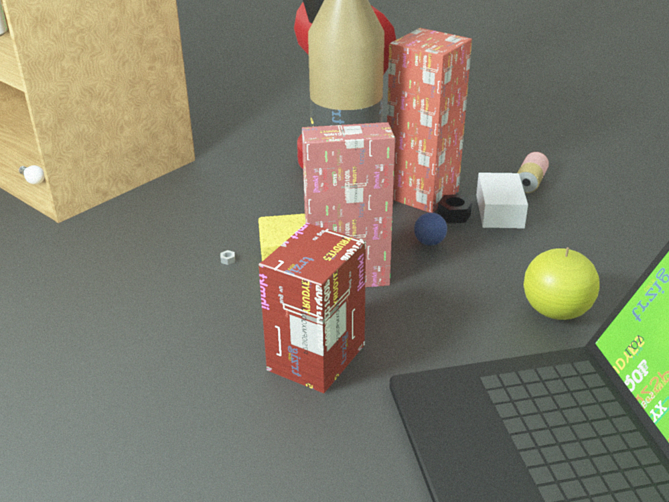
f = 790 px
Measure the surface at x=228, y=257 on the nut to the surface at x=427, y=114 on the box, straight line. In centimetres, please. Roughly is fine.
30cm

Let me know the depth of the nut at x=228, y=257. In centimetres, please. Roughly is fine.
93cm

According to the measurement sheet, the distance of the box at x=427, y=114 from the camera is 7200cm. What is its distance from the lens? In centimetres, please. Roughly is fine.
Roughly 96cm. The 7200cm figure must have the wrong number or unit.

